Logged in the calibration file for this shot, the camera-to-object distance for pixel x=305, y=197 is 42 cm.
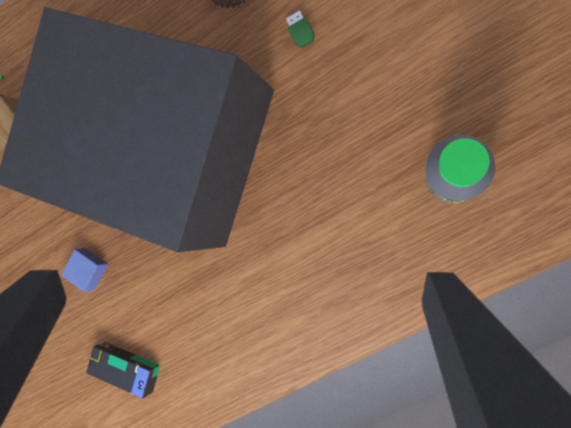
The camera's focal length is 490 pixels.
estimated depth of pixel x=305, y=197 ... 42 cm
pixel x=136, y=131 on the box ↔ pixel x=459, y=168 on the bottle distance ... 22.7 cm
